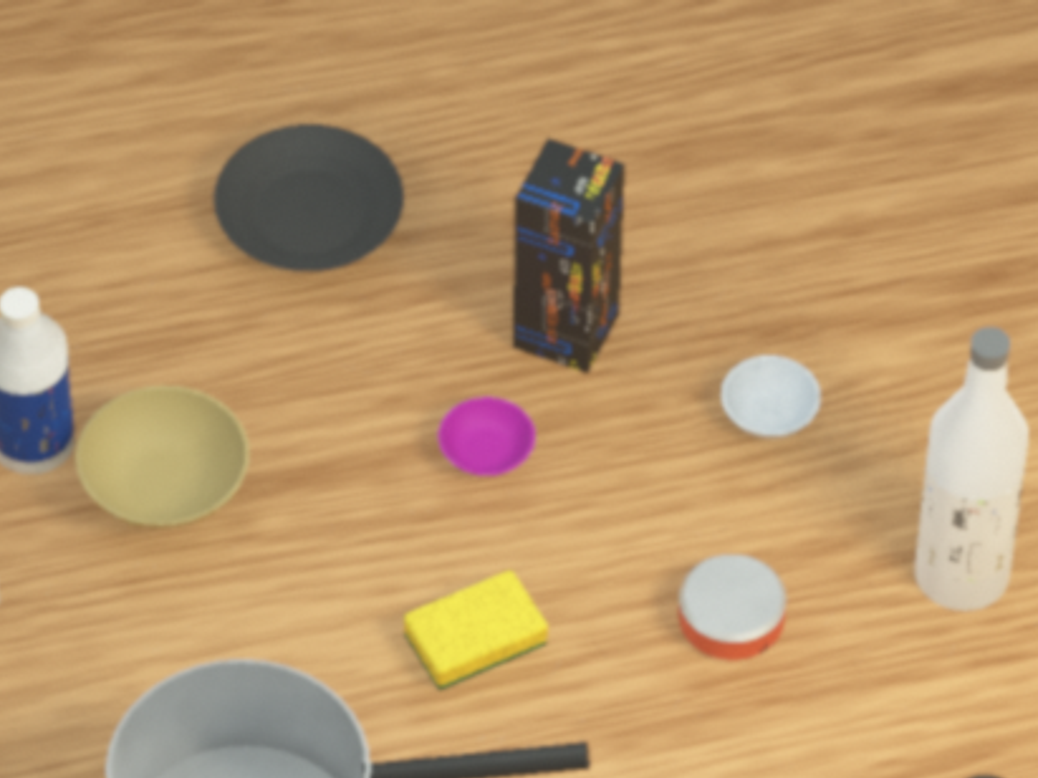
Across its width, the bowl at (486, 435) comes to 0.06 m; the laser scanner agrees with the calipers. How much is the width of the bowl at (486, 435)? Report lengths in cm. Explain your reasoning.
Real size ≈ 6.0 cm, as given
Answer: 6.0 cm
